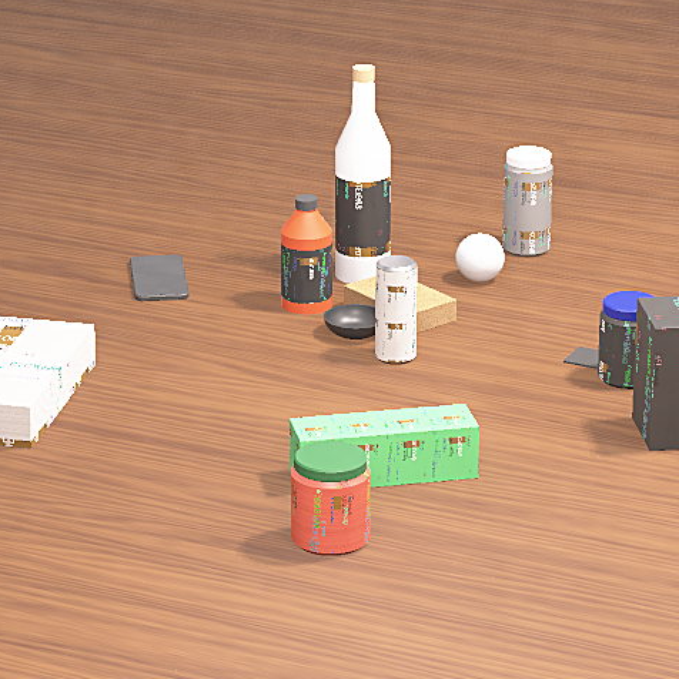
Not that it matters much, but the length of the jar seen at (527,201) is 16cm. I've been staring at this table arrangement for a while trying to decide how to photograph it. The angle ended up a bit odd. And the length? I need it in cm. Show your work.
Real size ≈ 16.0 cm (your figure)
There's nothing to calculate: the length is 16.0 cm.
